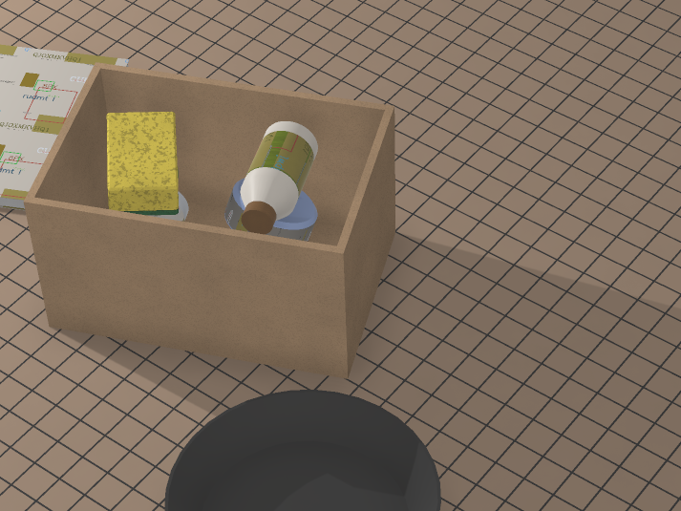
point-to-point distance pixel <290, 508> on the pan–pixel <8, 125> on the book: 0.6m.
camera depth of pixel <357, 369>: 1.8m.
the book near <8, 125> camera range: 2m.
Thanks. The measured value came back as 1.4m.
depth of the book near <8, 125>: 1.4m.
